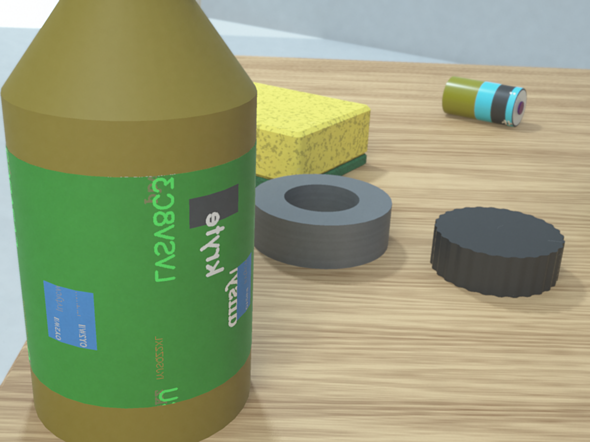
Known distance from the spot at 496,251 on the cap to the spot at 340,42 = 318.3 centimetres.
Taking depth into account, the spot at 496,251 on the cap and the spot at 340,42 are 318.3 centimetres apart.
